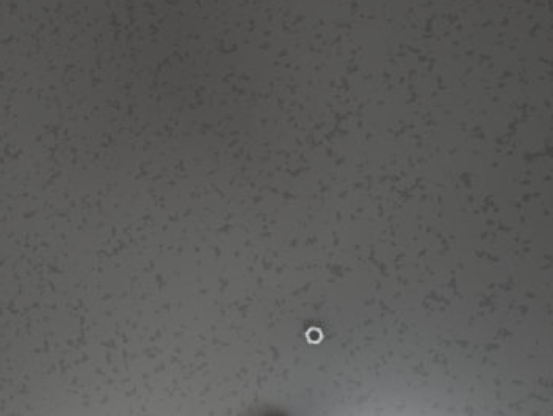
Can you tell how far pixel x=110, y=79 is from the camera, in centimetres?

about 34.4 cm

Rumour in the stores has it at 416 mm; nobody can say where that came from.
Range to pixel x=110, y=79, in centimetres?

about 34.4 cm

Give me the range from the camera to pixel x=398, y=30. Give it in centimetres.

about 33.1 cm

